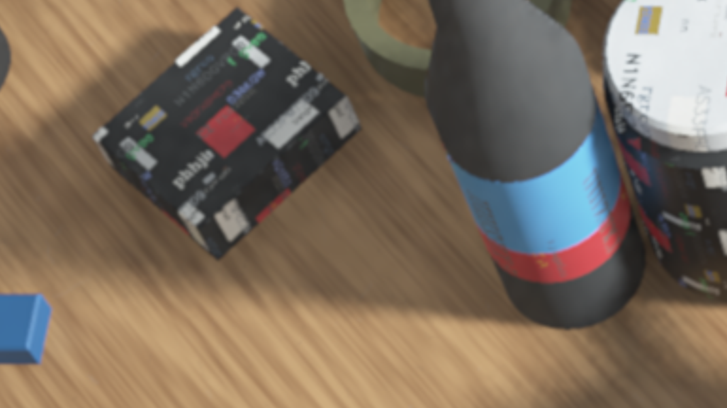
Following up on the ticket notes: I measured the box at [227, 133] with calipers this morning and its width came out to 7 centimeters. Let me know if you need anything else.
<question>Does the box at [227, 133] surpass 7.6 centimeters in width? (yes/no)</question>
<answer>no</answer>
